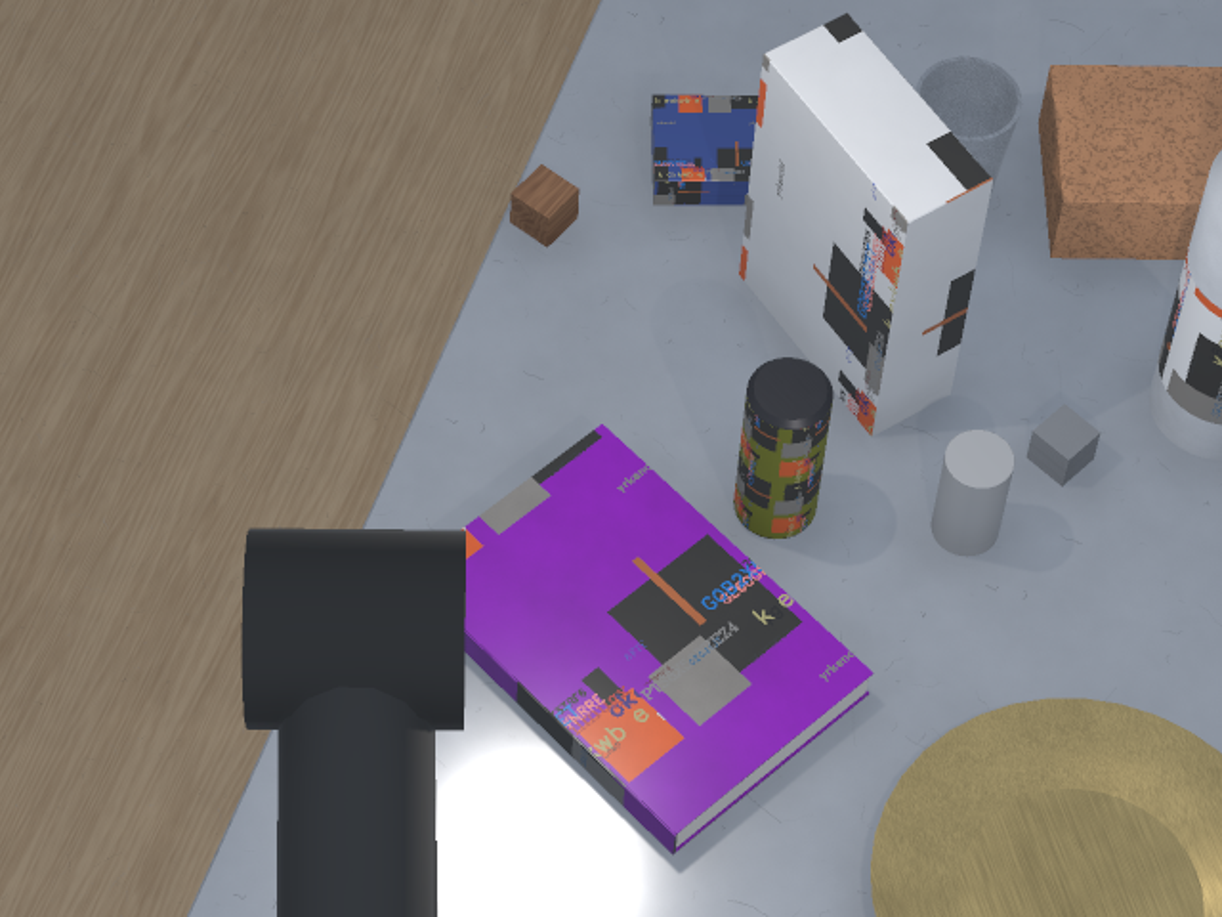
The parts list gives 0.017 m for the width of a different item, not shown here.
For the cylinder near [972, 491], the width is 0.04 m.
